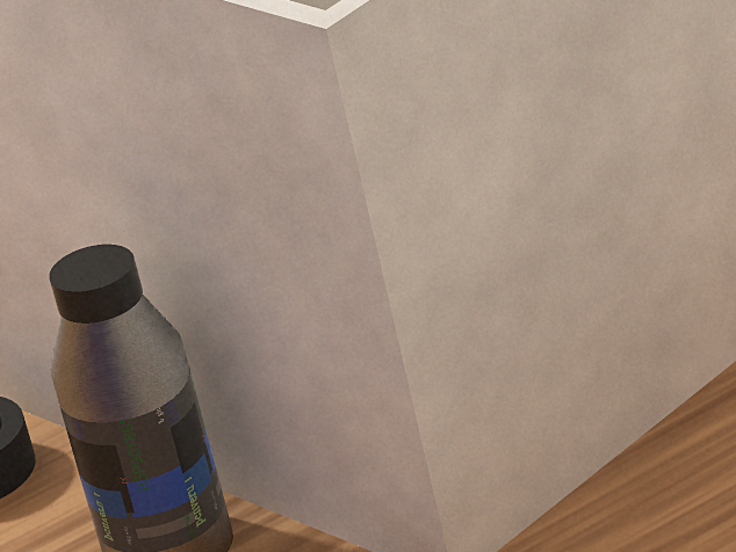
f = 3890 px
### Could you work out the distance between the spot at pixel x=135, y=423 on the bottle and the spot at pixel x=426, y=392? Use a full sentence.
Measured in 3D, the distance from the spot at pixel x=135, y=423 on the bottle to the spot at pixel x=426, y=392 is 0.3 feet.

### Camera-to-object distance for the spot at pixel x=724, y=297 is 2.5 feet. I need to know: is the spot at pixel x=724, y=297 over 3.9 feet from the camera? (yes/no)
no

